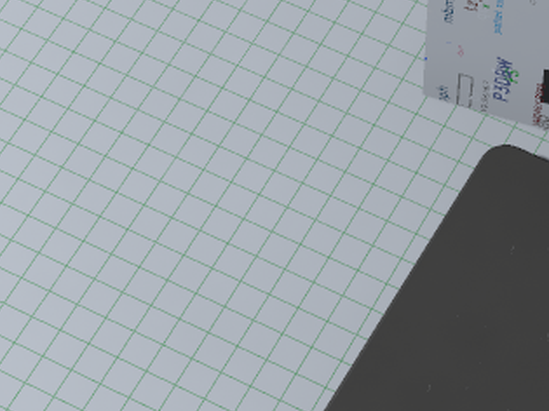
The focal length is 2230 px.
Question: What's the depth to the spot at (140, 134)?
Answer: 0.819 meters

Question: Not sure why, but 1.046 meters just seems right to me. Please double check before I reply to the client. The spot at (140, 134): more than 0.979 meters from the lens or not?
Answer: no

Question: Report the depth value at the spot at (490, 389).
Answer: 0.751 meters

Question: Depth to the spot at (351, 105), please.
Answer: 0.823 meters

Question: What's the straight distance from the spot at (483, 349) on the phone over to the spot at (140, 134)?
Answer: 0.153 meters

